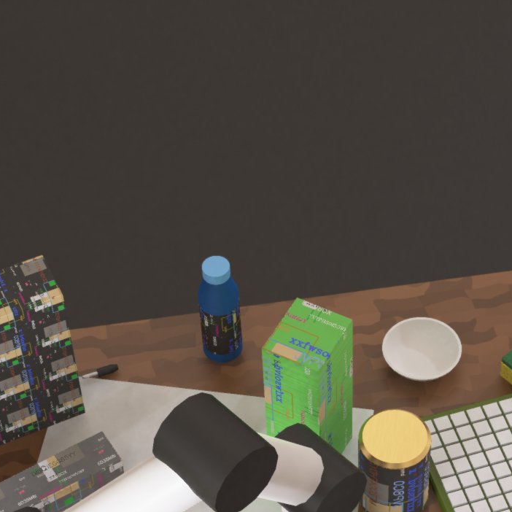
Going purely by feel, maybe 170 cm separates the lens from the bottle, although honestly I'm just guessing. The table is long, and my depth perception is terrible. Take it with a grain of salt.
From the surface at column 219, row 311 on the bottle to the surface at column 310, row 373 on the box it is 22 cm.
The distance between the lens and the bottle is 194 cm.
